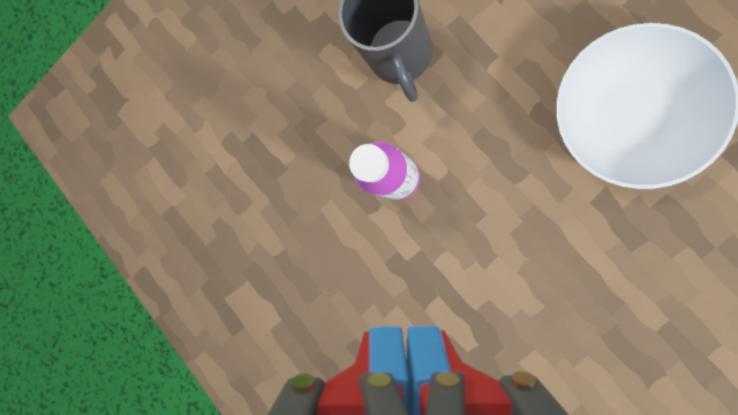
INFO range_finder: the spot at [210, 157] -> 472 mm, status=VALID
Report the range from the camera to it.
472 mm
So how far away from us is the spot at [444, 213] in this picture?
about 418 mm
